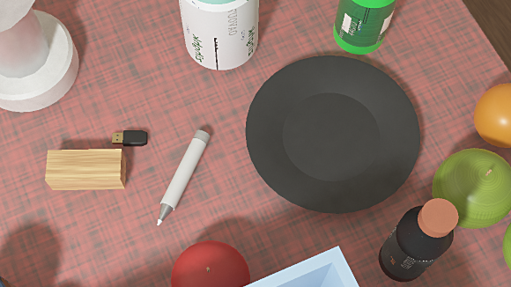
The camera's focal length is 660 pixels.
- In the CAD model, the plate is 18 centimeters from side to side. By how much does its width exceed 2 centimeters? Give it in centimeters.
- 16 centimeters
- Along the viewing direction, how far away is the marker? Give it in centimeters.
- 66.7 centimeters
